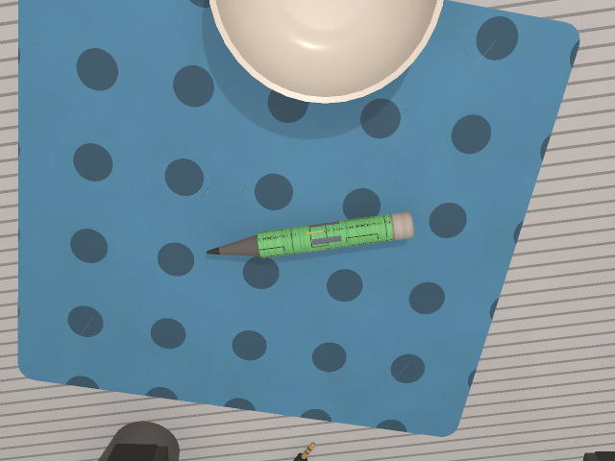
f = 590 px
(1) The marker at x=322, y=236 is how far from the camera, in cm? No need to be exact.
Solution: 34 cm
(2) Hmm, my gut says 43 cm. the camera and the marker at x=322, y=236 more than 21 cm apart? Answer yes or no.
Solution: yes
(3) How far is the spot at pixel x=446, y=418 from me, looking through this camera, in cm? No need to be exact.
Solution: 40 cm
